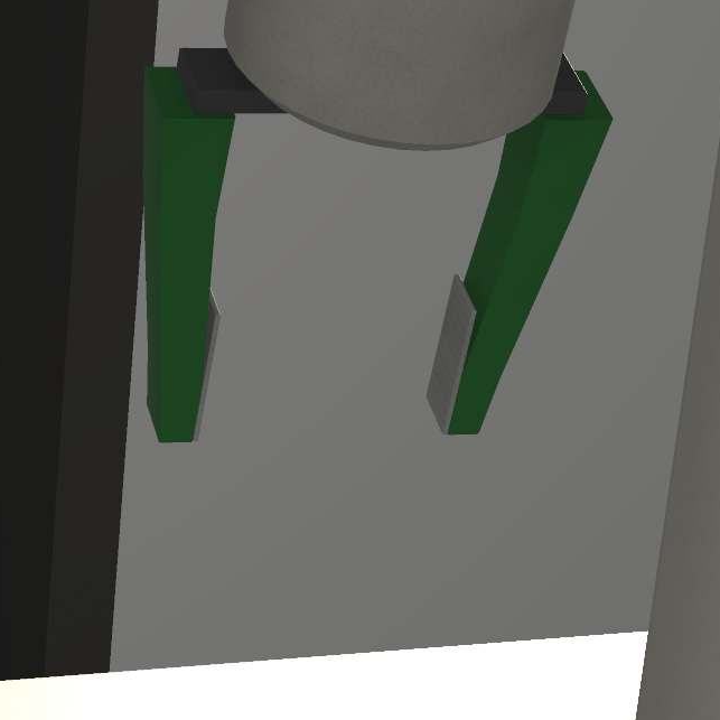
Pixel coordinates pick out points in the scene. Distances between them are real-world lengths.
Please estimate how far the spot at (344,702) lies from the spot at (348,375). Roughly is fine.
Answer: 203 cm.
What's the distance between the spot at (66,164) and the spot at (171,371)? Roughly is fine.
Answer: 149 cm.
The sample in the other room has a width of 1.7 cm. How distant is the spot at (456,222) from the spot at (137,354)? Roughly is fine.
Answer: 37 cm.
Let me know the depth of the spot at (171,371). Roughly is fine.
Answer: 68 cm.
